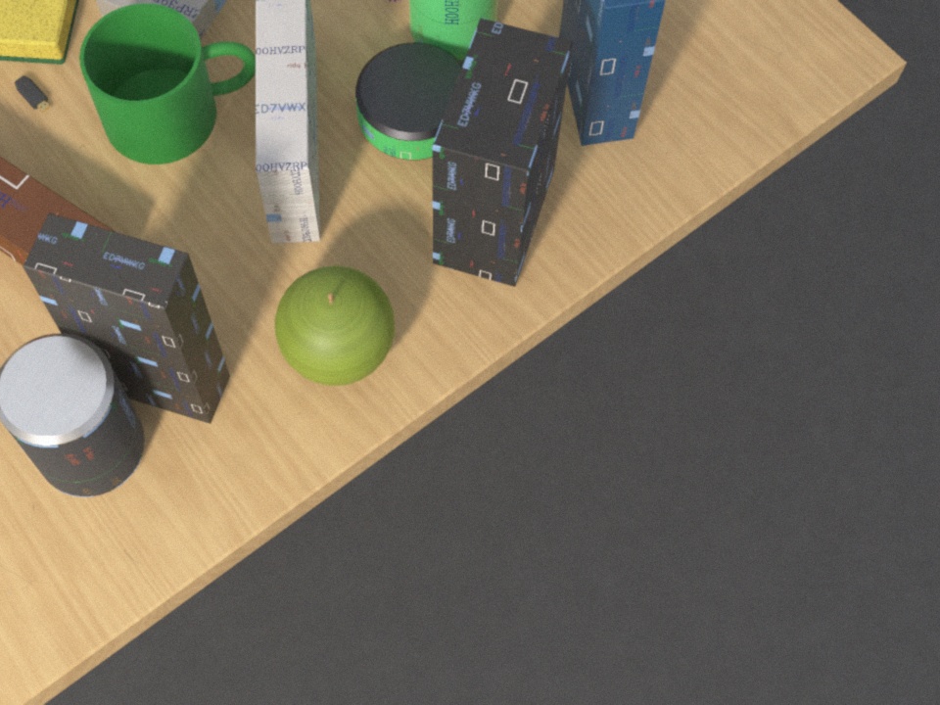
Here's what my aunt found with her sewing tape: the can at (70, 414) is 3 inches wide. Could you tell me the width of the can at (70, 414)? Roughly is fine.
3 inches
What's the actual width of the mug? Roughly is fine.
5 inches
